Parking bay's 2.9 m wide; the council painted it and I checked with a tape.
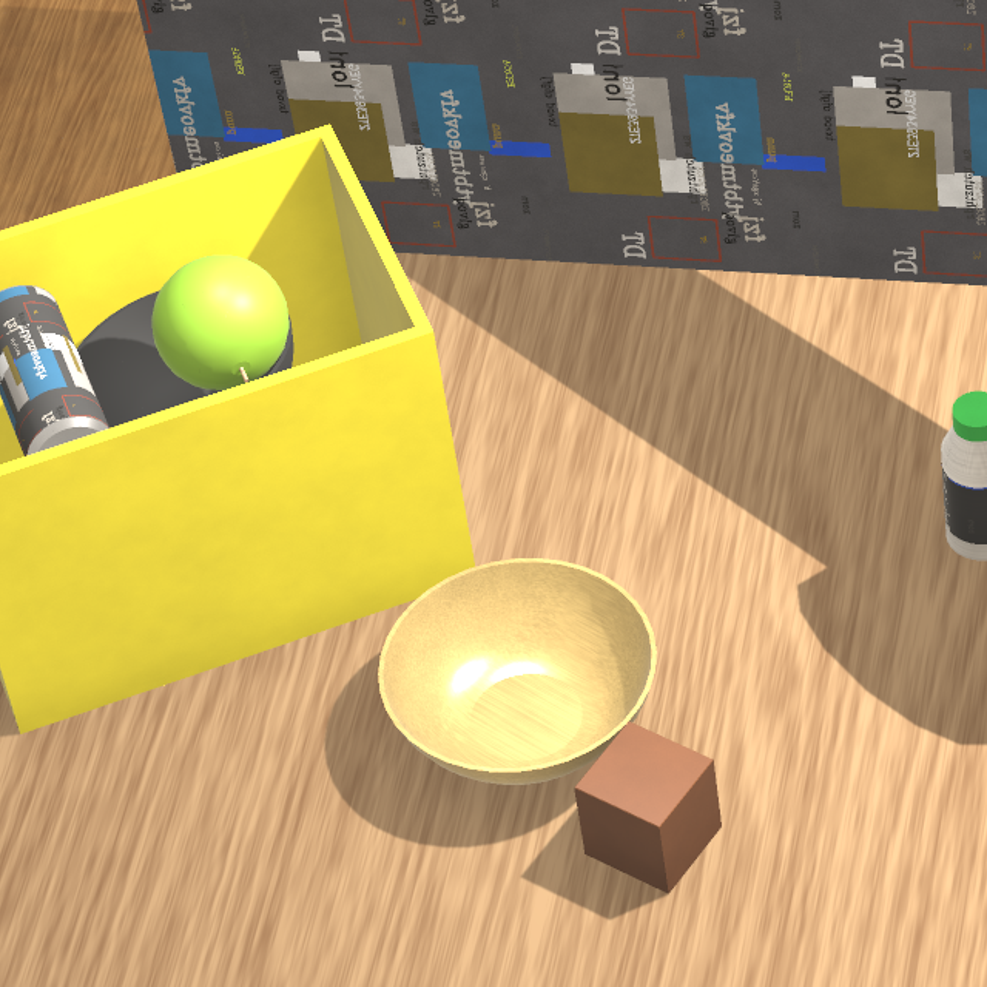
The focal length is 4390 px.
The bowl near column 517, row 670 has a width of 0.15 m.
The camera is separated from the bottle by 2.65 m.
